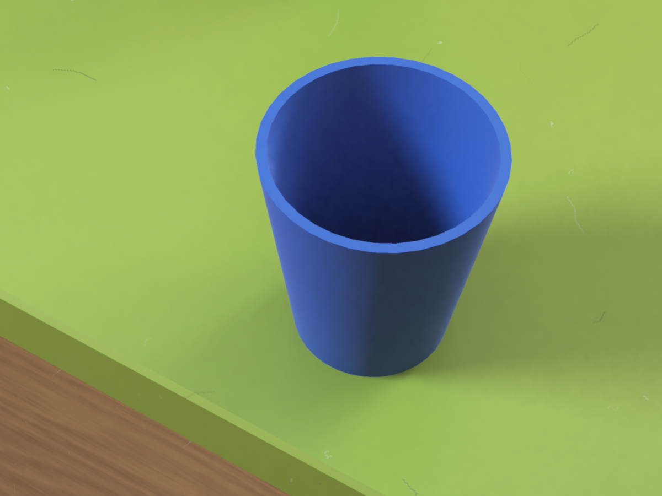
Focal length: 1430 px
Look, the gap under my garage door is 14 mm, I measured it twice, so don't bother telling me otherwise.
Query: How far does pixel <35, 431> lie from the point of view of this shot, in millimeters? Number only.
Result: 1483
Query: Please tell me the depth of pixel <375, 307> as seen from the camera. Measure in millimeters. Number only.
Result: 390
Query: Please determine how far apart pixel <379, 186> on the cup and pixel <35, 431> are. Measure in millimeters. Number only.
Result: 1116
